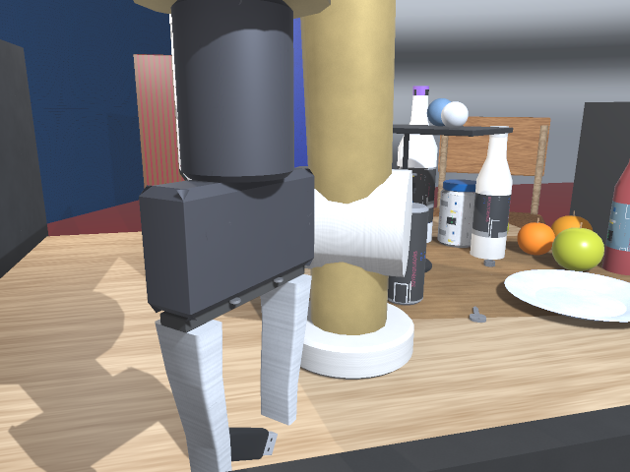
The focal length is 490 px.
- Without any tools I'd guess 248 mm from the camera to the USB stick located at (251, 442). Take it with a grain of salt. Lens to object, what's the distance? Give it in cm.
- 26.1 cm from the camera.
